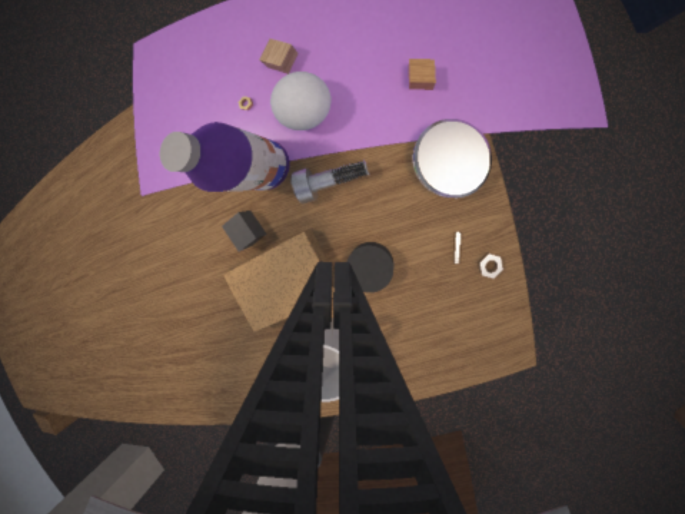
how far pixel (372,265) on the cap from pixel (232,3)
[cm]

40.5 centimeters

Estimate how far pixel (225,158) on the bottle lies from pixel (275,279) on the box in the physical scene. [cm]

17.4 centimeters

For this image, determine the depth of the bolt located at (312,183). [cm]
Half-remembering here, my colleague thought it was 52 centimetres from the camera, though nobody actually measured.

35.7 centimeters

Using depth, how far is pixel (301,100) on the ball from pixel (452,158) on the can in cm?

16.6 centimeters

